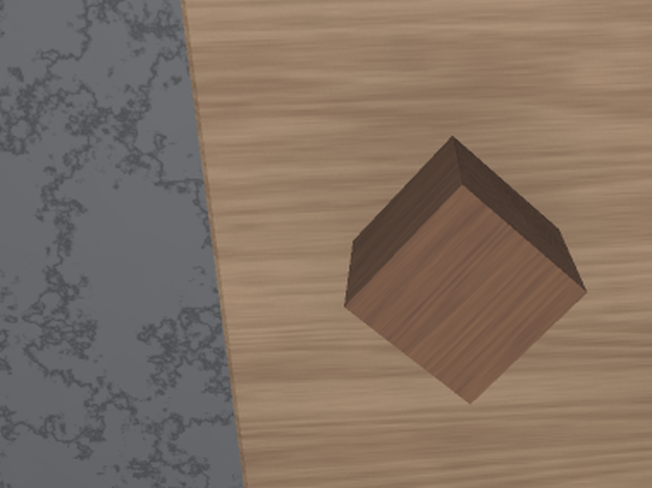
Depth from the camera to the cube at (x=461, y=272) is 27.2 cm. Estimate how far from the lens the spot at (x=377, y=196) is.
Depth: 32.2 cm.
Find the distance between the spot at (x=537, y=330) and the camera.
The depth is 27.8 cm.
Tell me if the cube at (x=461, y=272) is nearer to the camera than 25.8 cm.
No.
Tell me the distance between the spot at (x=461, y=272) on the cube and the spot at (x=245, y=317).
Straight line: 10.4 cm.
